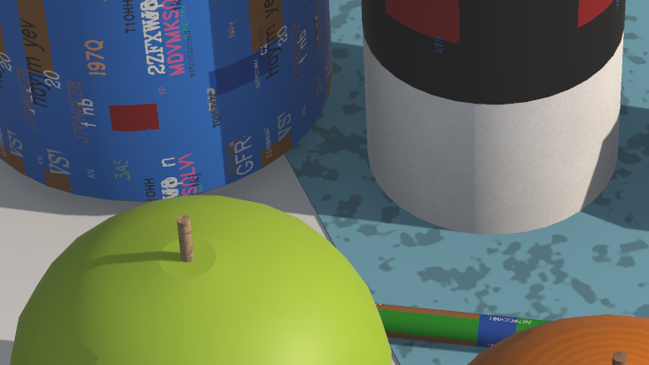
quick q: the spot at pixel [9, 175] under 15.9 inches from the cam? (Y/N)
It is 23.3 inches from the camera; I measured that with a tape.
N
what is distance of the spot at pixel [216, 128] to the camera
approx. 22.2 inches
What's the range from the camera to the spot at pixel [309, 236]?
approx. 19.1 inches
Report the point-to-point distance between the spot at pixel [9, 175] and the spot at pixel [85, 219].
approx. 1 inch
